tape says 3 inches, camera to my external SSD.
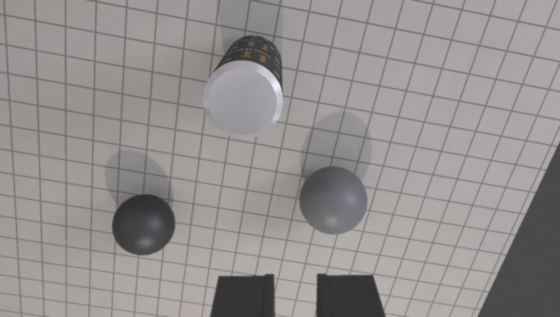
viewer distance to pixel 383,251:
19 inches.
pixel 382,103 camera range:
17 inches.
